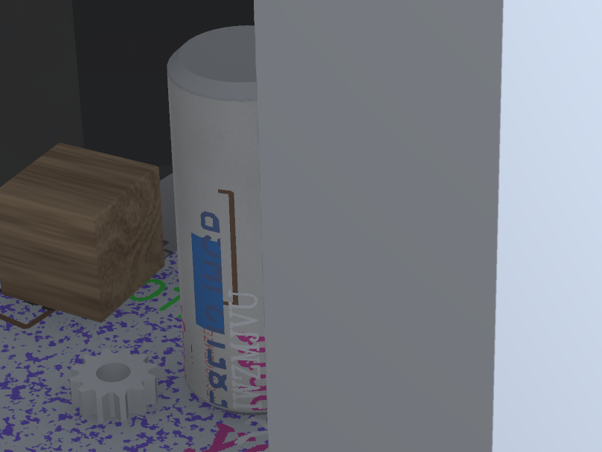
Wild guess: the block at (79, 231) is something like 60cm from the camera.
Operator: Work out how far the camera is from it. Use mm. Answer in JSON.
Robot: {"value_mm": 756}
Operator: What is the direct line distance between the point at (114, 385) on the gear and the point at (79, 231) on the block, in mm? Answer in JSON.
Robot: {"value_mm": 69}
